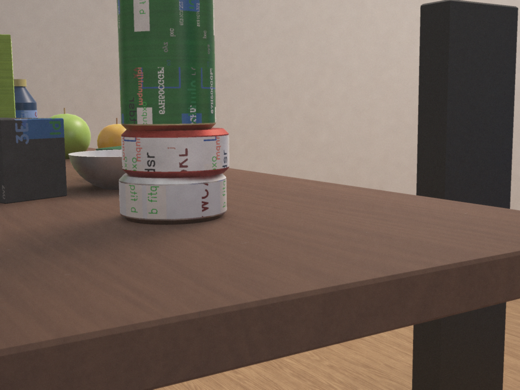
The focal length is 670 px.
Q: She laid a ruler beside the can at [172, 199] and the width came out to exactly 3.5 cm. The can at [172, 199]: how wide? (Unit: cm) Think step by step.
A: Physical size = 3.5 cm (given)
No estimate is needed, so the answer is 3.5 cm.
